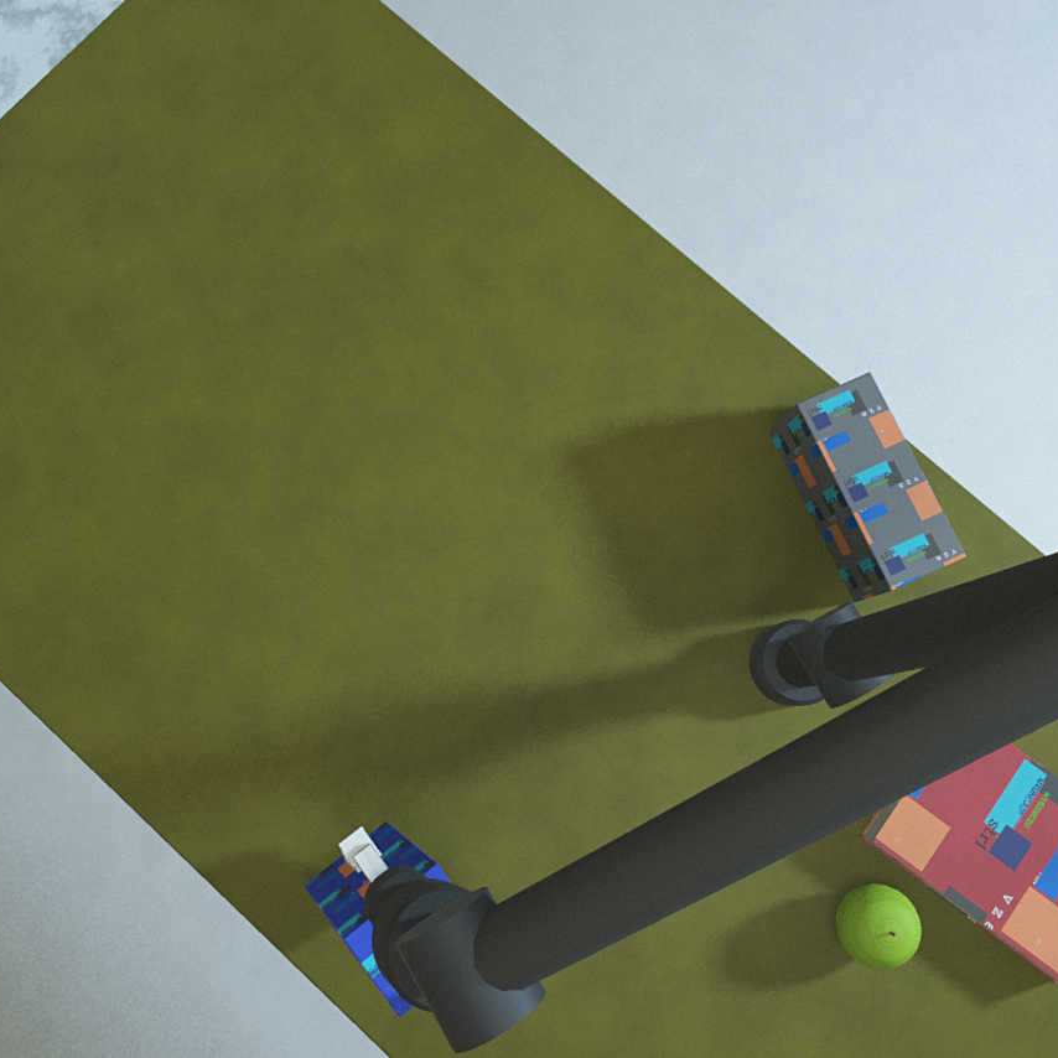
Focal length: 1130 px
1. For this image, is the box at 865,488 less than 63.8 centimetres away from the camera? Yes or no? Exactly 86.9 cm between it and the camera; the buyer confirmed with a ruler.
No
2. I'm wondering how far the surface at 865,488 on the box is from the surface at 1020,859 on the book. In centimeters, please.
31.3 centimetres
